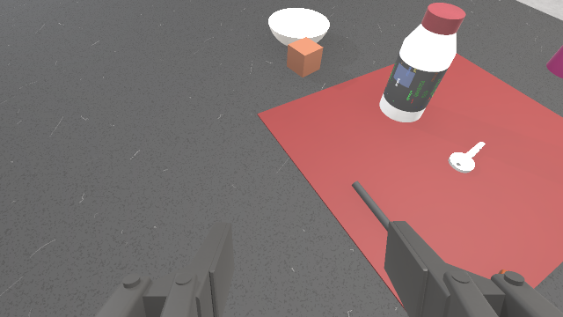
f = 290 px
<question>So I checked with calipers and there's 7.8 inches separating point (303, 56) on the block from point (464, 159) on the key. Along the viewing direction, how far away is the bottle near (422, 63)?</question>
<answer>The camera is 10 inches from the bottle near (422, 63).</answer>
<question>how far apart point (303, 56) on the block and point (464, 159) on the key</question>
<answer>7.8 inches</answer>
